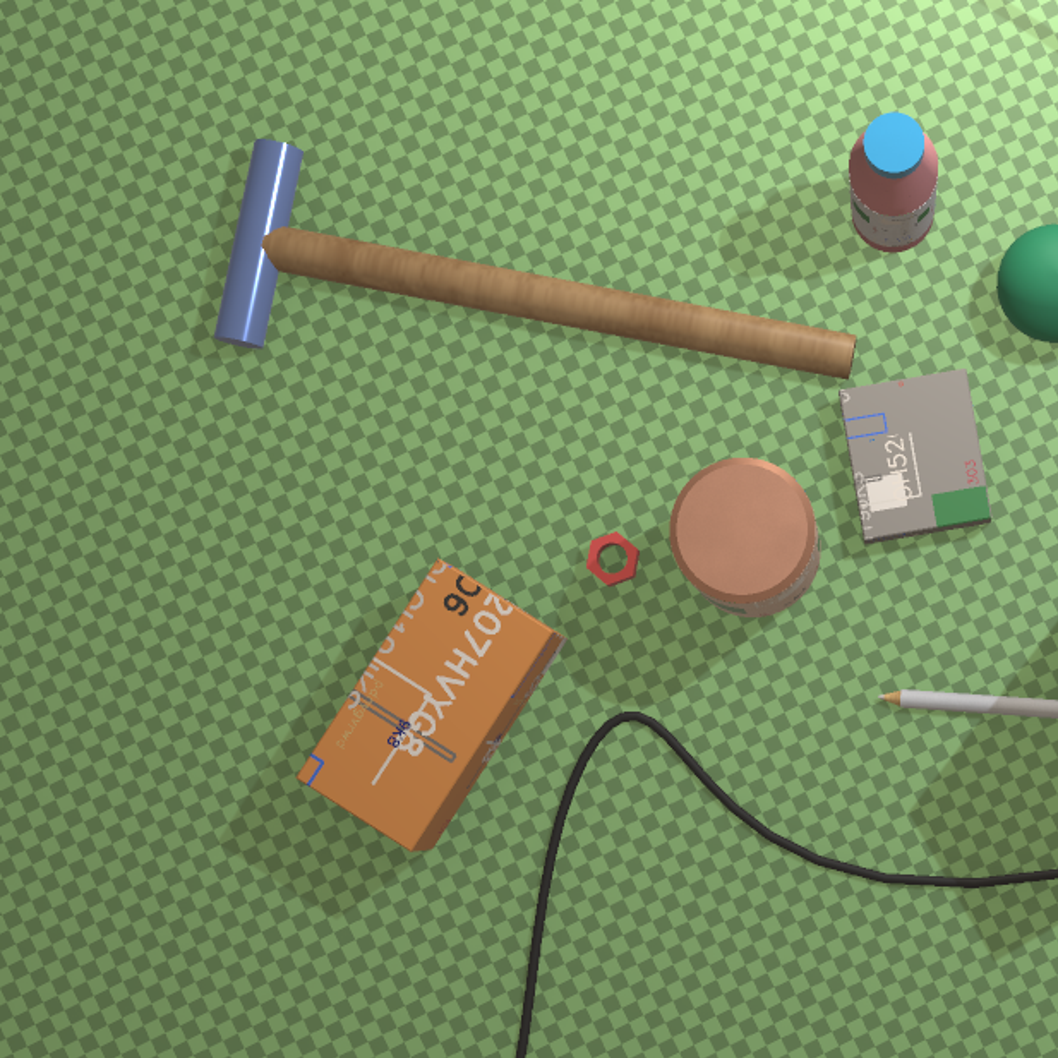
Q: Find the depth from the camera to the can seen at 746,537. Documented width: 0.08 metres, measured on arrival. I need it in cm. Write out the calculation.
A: True size = 8.0 cm (your figure)
Opposite edges: (691, 479), (804, 592)
Size in the image = √((804 - 691)² + (592 - 479)²) = 160 px
Focal length ≈ 2480 px
Distance from the camera = focal length · true size / size in the image = 2480 · 8.0 / 160 = 124.0 cm
